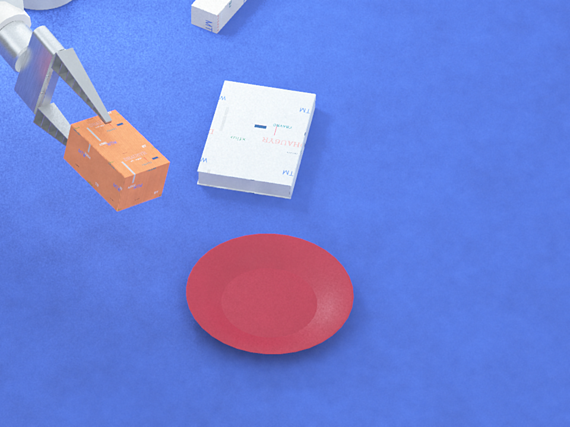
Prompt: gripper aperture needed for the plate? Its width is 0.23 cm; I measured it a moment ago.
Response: About 0.23 m, going by the photo. Is 0.23 cm a typo?

